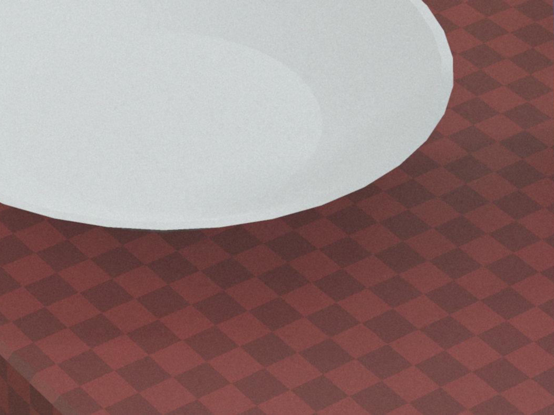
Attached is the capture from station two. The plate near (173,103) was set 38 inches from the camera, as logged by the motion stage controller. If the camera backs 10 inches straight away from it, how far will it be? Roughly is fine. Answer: 48 inches
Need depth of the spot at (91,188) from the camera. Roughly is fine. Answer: approx. 36 inches
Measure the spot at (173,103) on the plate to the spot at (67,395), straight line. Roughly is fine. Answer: approx. 6 inches
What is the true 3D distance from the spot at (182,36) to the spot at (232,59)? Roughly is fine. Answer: approx. 1 inch
